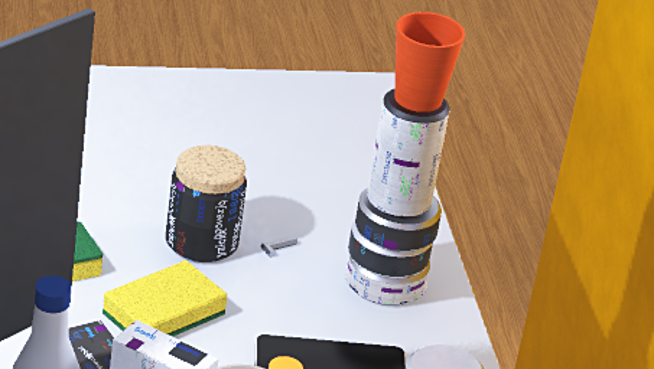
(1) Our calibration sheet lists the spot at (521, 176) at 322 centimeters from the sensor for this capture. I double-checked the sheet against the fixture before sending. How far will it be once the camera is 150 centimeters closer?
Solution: 172 centimeters
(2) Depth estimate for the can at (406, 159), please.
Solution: about 175 centimeters
